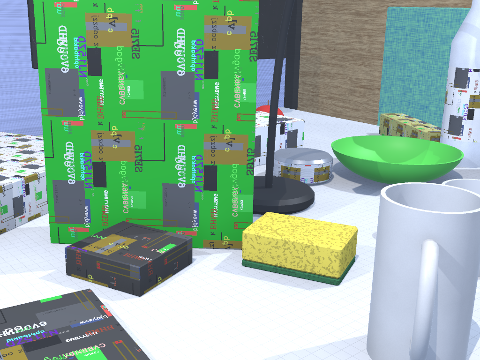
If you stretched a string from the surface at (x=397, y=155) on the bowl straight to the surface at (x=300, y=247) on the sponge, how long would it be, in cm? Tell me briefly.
About 45.1 centimetres.
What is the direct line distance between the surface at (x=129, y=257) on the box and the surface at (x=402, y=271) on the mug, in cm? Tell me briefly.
I'd say 23 centimetres.
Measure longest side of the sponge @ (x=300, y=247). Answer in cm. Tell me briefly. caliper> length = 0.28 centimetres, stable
0.28 centimetres can't be right. It looks like about 10.6 centimetres.
